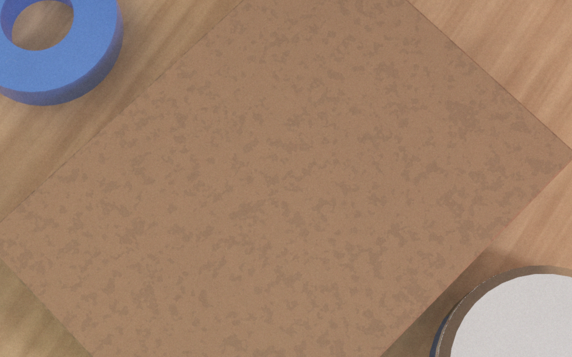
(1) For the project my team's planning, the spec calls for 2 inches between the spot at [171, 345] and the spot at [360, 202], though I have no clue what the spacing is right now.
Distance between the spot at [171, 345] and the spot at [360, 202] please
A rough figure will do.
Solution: I get 4 inches.
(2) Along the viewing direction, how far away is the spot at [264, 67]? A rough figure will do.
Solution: 16 inches, roughly.
